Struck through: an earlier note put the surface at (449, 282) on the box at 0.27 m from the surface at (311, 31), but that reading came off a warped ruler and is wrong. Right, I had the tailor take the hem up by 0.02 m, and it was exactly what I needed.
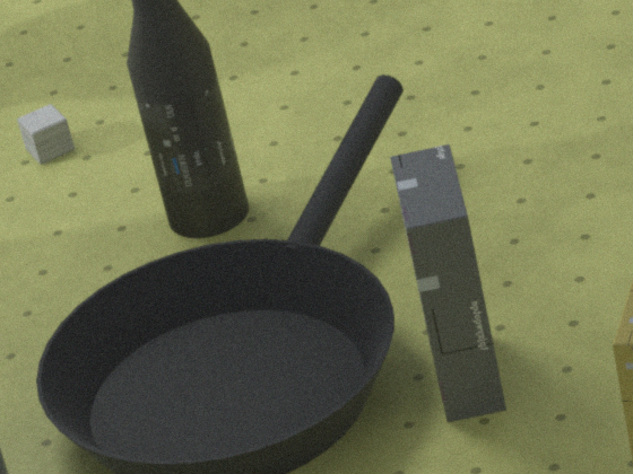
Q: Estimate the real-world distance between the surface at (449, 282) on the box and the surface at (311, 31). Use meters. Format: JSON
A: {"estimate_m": 0.54}
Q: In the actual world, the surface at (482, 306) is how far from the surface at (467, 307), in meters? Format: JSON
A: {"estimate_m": 0.01}
